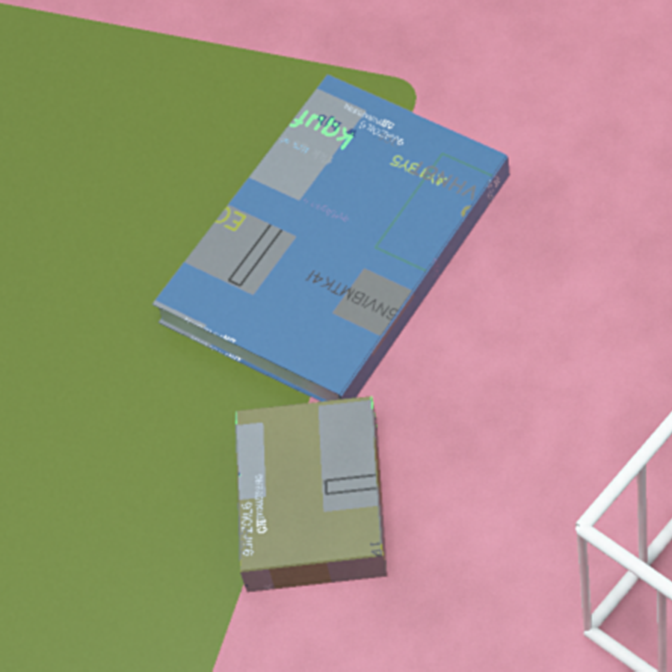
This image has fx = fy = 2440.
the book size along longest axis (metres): 0.18
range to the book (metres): 1.37
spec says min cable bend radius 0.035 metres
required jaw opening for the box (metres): 0.07
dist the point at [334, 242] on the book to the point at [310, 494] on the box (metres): 0.16
